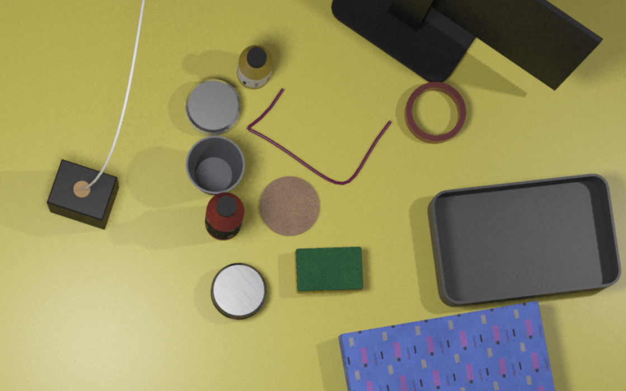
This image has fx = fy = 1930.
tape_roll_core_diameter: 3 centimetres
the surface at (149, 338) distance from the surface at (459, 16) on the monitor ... 68 centimetres
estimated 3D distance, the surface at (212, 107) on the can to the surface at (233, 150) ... 9 centimetres
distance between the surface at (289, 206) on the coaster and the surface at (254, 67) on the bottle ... 23 centimetres
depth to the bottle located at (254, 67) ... 291 centimetres
